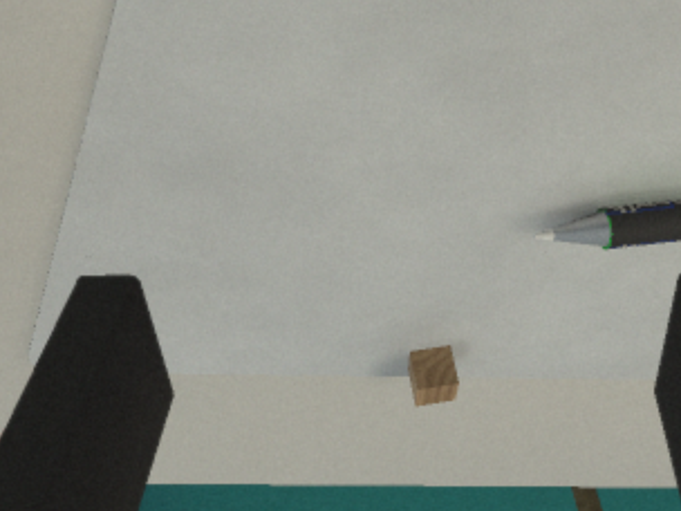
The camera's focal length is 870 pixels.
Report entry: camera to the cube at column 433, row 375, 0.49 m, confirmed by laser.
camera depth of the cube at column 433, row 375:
0.49 m
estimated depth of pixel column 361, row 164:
0.346 m
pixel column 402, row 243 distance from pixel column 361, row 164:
0.065 m
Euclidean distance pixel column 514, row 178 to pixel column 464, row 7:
0.105 m
